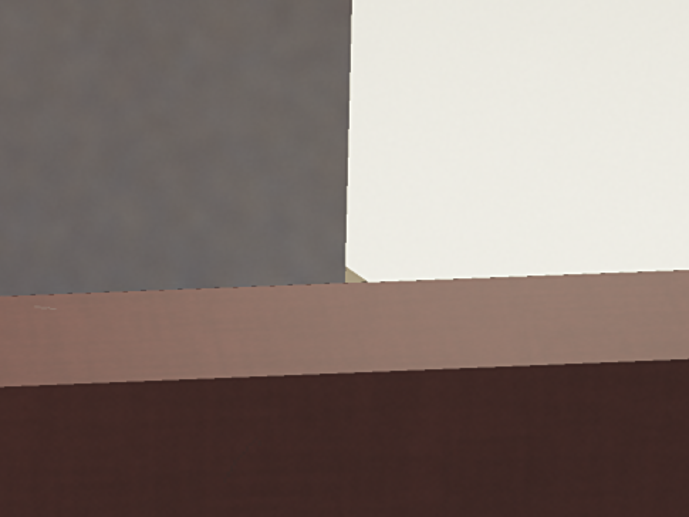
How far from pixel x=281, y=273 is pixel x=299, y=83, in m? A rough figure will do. 0.04 m
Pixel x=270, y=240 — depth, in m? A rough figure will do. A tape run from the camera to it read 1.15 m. 1.15 m
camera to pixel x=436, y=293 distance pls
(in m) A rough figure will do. 0.59 m
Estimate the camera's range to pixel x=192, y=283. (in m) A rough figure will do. 1.15 m
